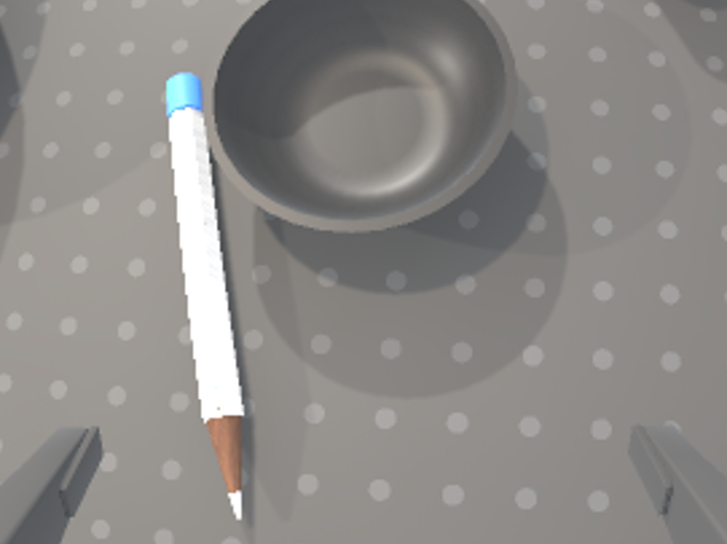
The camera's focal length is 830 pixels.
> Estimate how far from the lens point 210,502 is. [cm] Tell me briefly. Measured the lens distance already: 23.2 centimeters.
23.2 cm.
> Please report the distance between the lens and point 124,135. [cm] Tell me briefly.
The depth is 27.3 cm.
